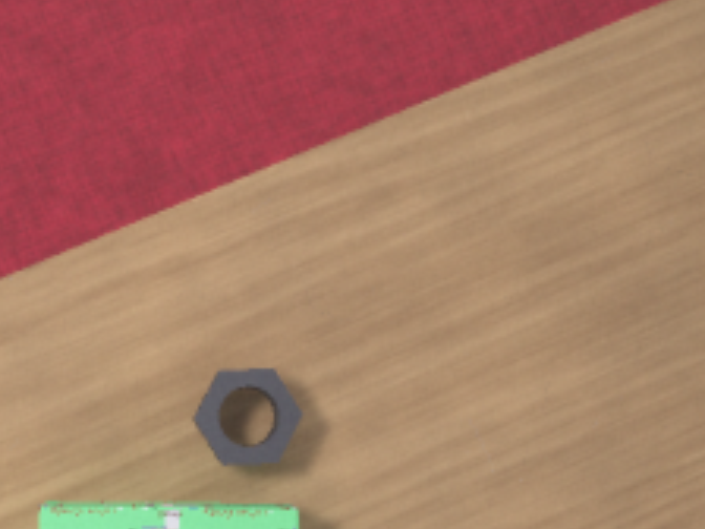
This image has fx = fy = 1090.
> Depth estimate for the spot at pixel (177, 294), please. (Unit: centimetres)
46cm
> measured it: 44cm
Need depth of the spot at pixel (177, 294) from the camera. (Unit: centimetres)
44cm
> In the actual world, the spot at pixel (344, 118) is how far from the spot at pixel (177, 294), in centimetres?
100cm
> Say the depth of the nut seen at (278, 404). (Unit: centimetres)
42cm
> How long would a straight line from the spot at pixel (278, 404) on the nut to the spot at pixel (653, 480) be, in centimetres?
16cm
